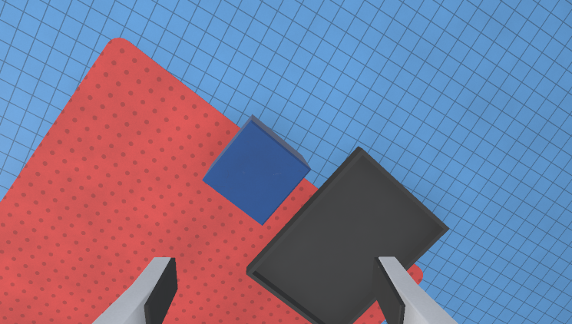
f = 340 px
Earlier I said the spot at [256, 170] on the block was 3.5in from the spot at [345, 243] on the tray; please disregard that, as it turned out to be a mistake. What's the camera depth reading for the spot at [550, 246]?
12.8in
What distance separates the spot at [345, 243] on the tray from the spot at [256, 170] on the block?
4.8in
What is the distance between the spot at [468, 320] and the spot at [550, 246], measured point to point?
4in
